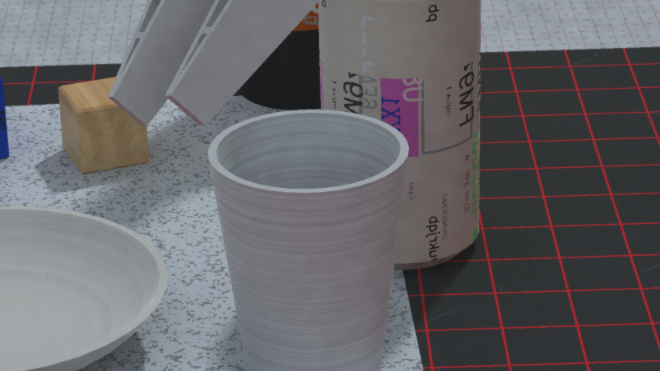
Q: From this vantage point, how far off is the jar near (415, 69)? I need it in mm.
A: Relative to the camera, the jar near (415, 69) sits at a depth of 911 mm.
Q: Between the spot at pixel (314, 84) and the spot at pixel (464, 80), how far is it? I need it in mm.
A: As the crow flies, the spot at pixel (464, 80) to the spot at pixel (314, 84) is 184 mm.
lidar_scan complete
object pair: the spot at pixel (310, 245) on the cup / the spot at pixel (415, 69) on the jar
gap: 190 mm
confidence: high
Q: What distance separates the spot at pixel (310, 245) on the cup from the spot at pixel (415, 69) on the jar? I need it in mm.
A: Between the spot at pixel (310, 245) on the cup and the spot at pixel (415, 69) on the jar, the distance is 190 mm.
